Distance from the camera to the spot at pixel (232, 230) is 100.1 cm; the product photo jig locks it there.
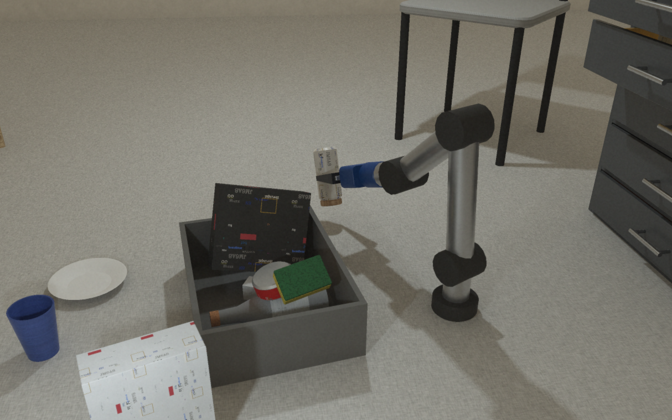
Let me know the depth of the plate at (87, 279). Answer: The camera is 106.4 cm from the plate at (87, 279).
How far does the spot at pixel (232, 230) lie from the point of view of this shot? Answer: 100.1 cm from the camera.
